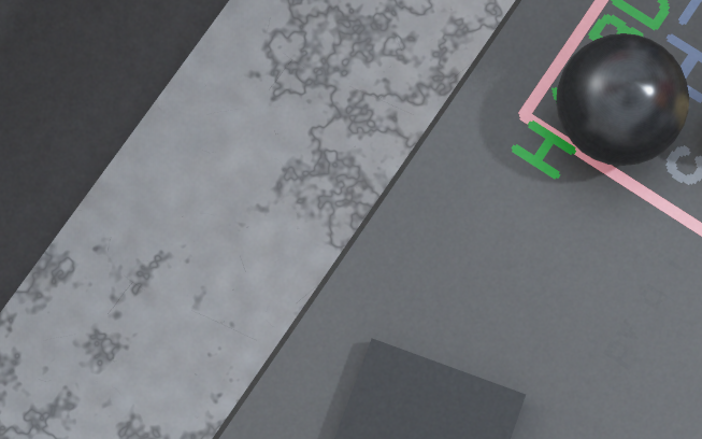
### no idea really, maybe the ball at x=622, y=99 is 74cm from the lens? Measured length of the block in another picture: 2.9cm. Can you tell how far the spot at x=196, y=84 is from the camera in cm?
149.8 cm

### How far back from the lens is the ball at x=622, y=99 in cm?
63.8 cm

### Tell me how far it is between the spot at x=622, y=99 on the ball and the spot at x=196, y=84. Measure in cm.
88.5 cm

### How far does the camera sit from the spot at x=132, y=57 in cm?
137.5 cm

